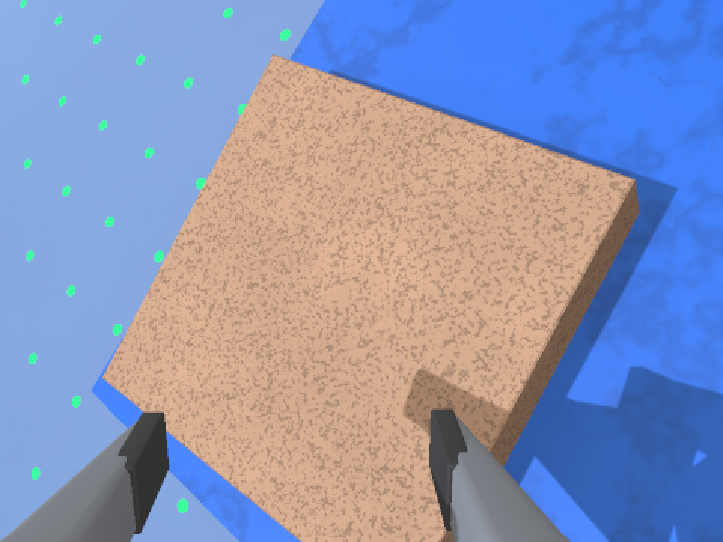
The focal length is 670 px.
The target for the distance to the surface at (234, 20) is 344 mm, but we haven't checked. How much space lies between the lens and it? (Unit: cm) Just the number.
38.8

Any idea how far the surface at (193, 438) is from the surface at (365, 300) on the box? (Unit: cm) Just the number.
9.7

